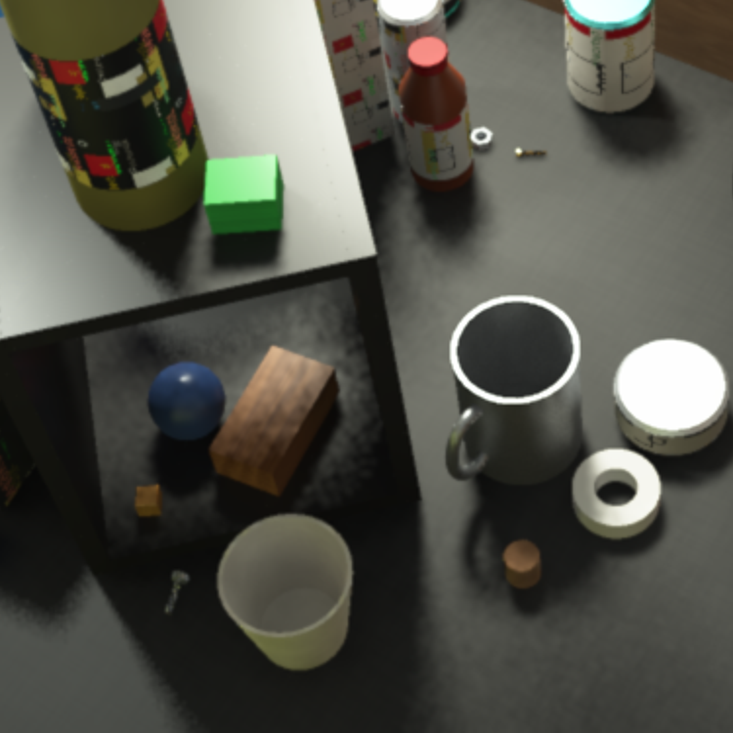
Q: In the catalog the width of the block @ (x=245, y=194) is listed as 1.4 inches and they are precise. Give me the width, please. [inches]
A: 1.4 inches
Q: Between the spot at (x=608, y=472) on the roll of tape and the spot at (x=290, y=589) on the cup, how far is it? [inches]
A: 7.2 inches
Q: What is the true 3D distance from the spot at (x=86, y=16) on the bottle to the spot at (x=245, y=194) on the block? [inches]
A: 4.9 inches
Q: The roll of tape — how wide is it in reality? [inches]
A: 1.8 inches
